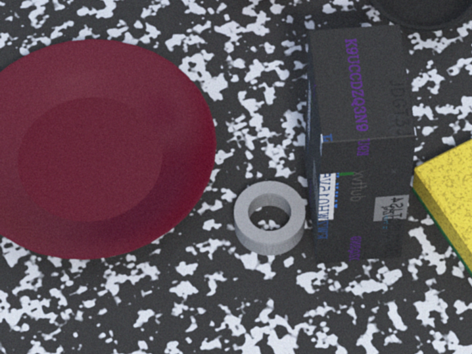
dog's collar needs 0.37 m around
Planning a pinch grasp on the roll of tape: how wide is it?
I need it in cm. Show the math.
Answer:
Distance ≈ 141.0 cm
Endpoints: (234, 218), (304, 218)
Span in pixels = 304 - 234 = 70 px
Focal length ≈ 1920 px
Real span = distance · span in pixels / focal length = 141.0 · 70 / 1920 = 5.1 cm
